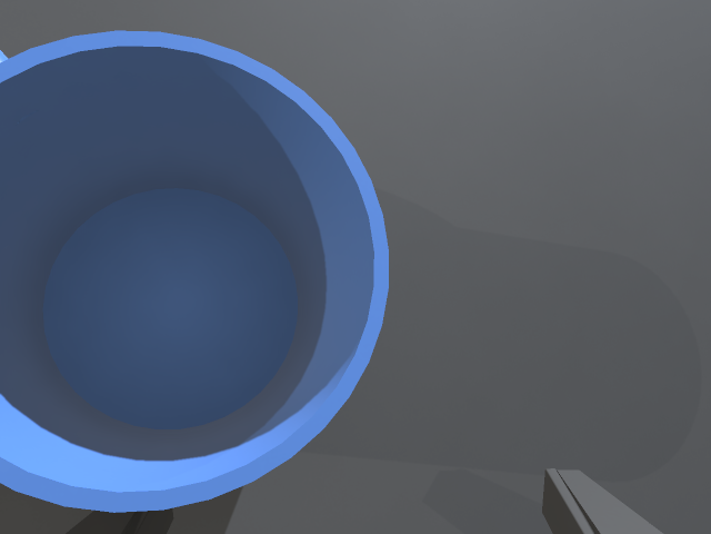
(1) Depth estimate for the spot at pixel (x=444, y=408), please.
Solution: 194 millimeters
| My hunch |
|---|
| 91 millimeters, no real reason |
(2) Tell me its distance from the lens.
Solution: 194 millimeters
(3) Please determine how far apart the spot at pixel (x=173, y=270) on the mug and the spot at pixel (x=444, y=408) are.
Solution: 106 millimeters
